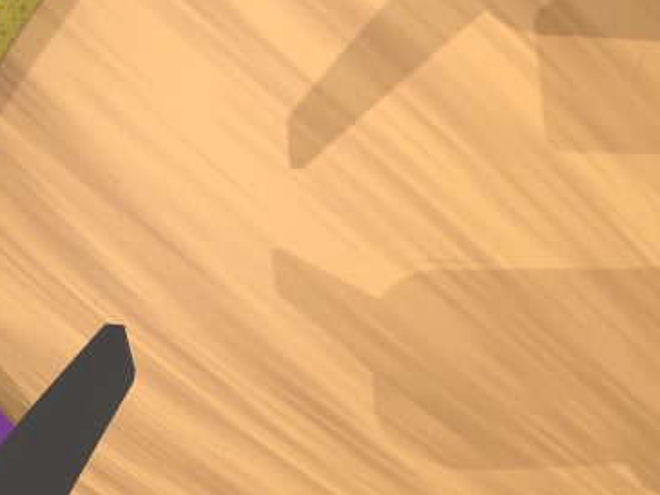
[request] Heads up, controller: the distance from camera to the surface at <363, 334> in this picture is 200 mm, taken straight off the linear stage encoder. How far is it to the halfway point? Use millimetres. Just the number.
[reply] 100
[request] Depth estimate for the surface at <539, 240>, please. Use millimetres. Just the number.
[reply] 179
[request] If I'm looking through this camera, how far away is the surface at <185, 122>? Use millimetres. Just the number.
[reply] 180
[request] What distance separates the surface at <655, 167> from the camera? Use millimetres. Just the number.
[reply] 165
